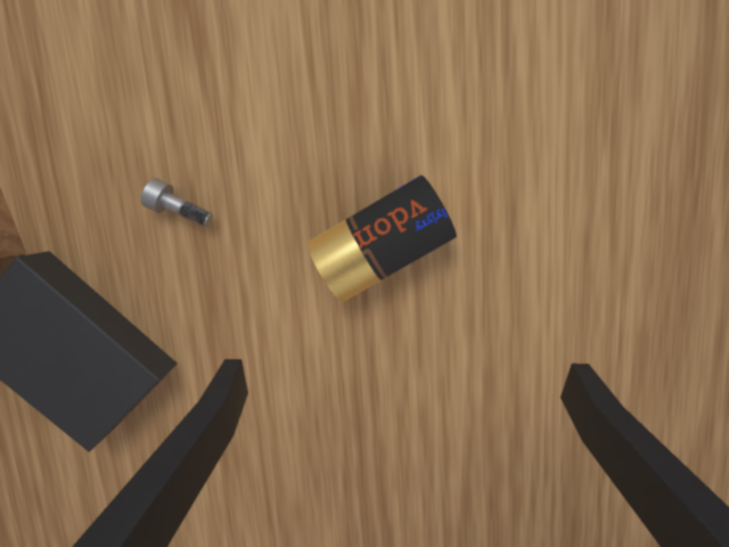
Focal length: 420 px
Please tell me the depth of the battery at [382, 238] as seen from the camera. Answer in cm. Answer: Depth: 18.1 centimeters.
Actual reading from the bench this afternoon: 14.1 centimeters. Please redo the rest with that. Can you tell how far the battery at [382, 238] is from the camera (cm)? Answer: It's 14.1 centimeters, as stated.
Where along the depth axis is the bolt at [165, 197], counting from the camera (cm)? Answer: It's 15.6 centimeters away.
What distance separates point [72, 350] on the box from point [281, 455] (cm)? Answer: 9.3 centimeters
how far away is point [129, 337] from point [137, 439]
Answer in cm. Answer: It comes to 5.1 centimeters.
